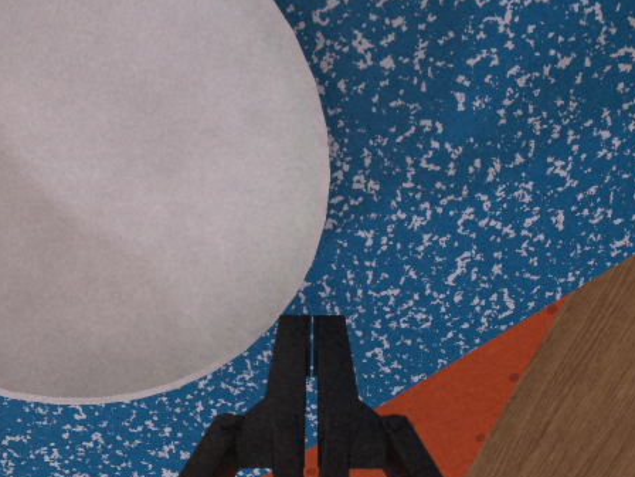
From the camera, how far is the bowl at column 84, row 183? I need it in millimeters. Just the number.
185
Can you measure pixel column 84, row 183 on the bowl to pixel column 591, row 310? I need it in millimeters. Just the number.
1189
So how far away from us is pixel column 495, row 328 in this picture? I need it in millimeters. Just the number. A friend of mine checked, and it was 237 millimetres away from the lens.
237
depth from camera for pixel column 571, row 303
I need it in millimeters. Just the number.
1110
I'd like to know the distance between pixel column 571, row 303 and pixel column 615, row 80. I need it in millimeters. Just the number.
1039
